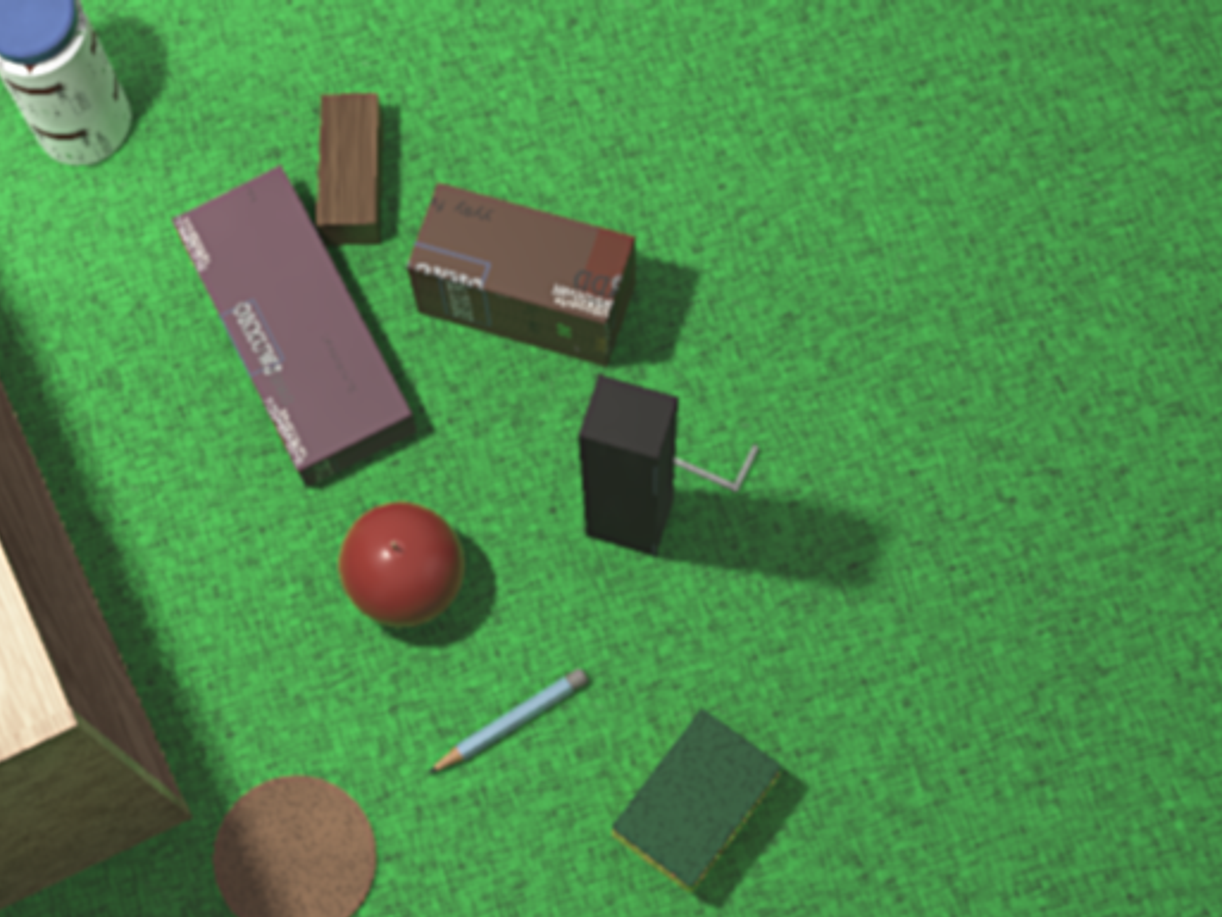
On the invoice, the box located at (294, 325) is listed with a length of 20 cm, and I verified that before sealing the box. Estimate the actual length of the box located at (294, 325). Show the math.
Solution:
Real span ≈ 20.0 cm (your figure)
No estimate is needed, so the answer is 20.0 cm.
